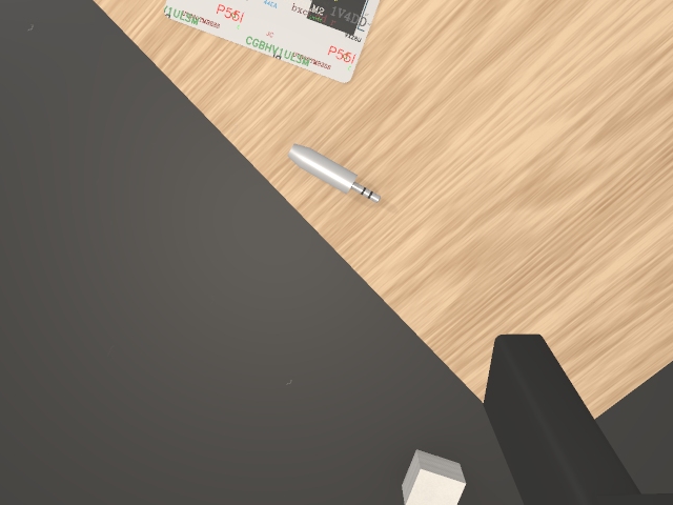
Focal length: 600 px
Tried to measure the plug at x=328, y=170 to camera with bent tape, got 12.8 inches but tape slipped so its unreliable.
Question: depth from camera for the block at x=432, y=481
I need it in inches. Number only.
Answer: 11.1

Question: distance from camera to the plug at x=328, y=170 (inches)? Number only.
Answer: 10.2

